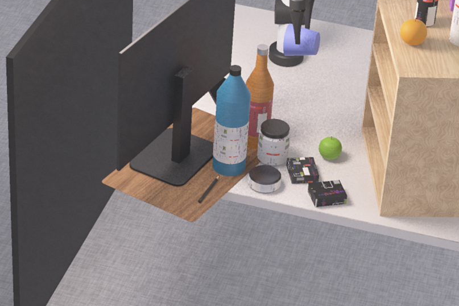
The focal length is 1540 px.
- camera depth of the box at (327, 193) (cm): 397
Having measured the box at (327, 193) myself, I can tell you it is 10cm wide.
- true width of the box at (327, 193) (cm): 10
